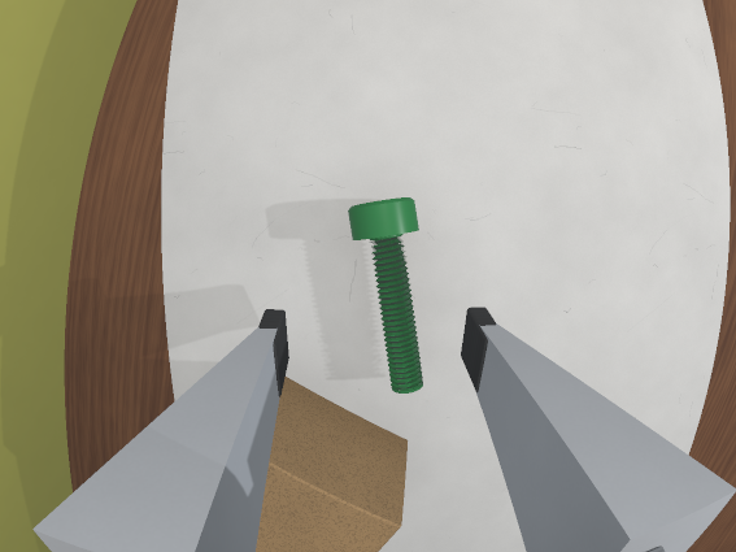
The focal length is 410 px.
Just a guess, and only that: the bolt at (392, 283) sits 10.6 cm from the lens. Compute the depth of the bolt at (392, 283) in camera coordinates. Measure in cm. Close to 17.8 cm.
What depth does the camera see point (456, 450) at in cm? Around 21 cm.
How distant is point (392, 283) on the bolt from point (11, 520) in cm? approx 83.5 cm
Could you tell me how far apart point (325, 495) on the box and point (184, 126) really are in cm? Estimated: 20 cm.
